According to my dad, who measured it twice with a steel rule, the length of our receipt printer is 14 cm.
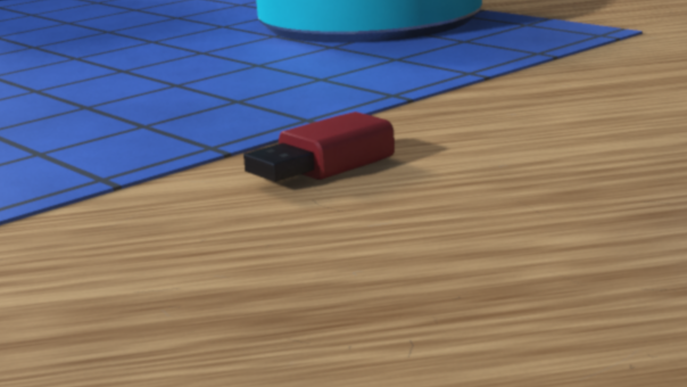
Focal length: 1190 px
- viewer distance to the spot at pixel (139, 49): 42.7 cm
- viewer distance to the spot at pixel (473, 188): 26.8 cm
